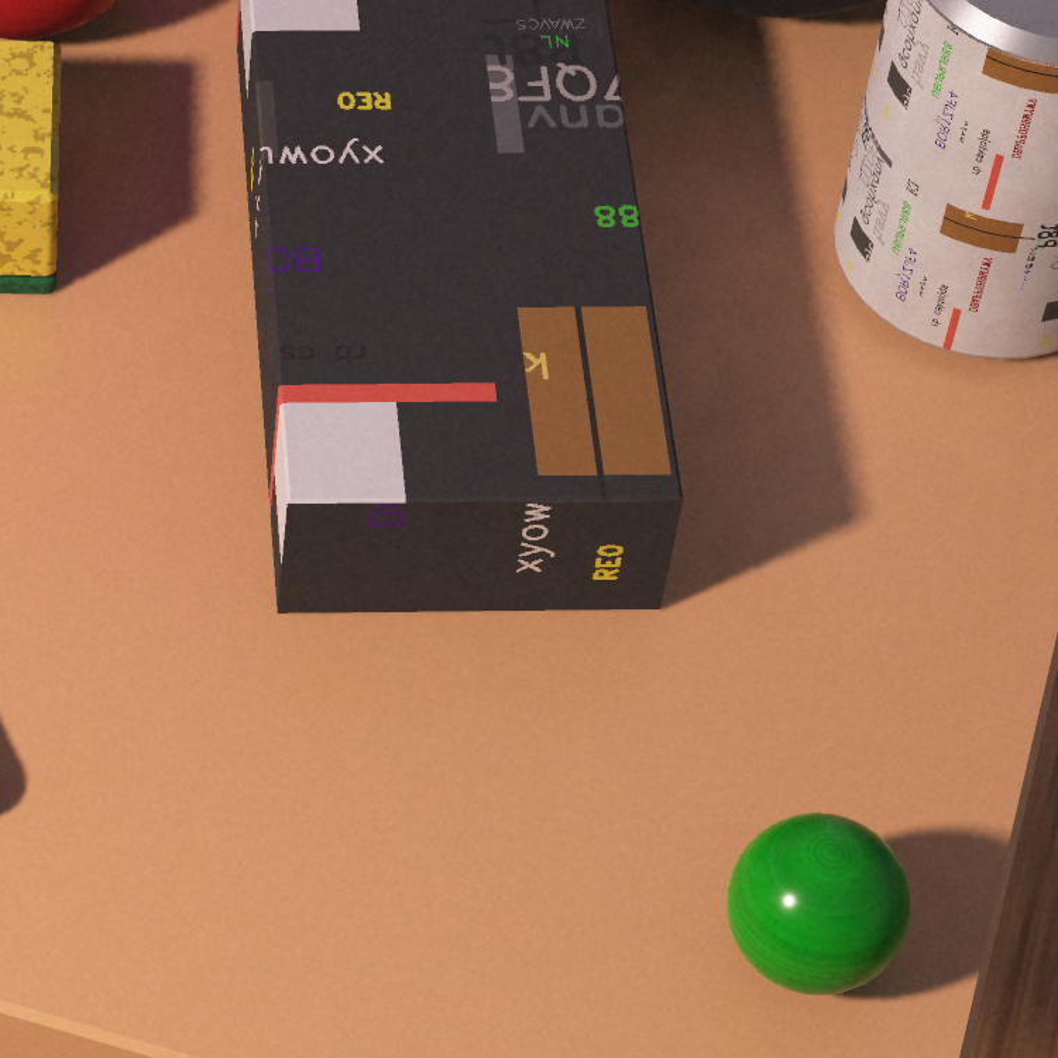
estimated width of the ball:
3.9 centimeters.
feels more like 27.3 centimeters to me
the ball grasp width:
3.9 centimeters.
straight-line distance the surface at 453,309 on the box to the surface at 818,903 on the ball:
17.8 centimeters.
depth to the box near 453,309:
97.2 centimeters.
